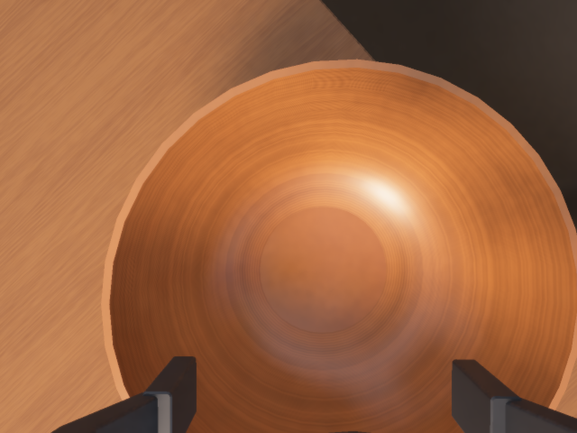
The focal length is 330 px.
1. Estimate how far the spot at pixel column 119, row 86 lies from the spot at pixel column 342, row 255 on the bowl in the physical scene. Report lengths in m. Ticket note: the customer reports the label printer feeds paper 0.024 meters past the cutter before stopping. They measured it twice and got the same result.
From the spot at pixel column 342, row 255 on the bowl to the spot at pixel column 119, row 86 it is 0.164 meters.
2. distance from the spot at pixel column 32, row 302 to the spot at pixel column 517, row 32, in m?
A string stretched from the spot at pixel column 32, row 302 to the spot at pixel column 517, row 32 would measure 0.528 meters.
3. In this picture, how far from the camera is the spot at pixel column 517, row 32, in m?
The z-distance from the camera to the spot at pixel column 517, row 32 is 0.386 meters.
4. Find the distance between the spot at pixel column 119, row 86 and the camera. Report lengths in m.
Seen from the camera, the spot at pixel column 119, row 86 lies at a depth of 0.193 meters.
